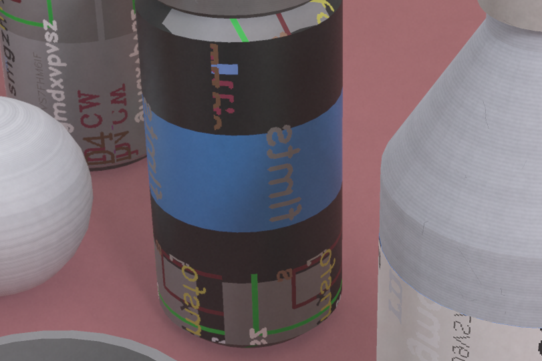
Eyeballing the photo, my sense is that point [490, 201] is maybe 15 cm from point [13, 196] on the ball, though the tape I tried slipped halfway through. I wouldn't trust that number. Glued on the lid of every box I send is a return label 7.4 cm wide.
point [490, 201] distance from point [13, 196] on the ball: 20 cm
